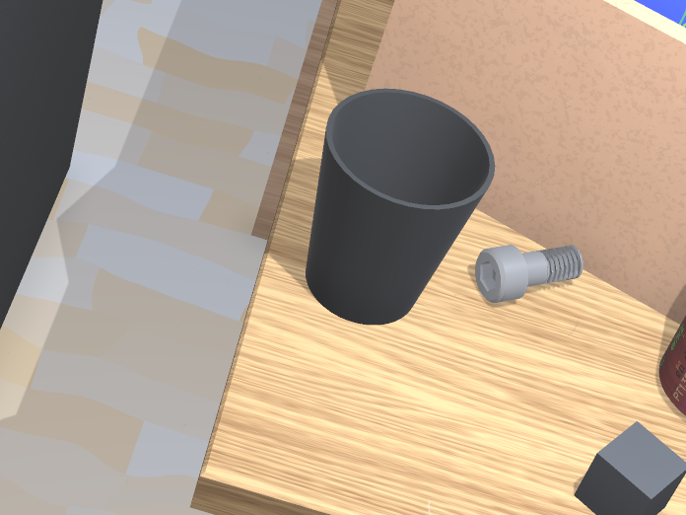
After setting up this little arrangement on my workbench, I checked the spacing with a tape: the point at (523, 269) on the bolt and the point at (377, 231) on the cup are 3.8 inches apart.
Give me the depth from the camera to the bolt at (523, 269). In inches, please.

In camera coordinates, the bolt at (523, 269) has a depth of 32.9 inches.

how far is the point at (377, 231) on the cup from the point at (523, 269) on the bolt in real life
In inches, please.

As the crow flies, the point at (523, 269) on the bolt to the point at (377, 231) on the cup is 3.8 inches.

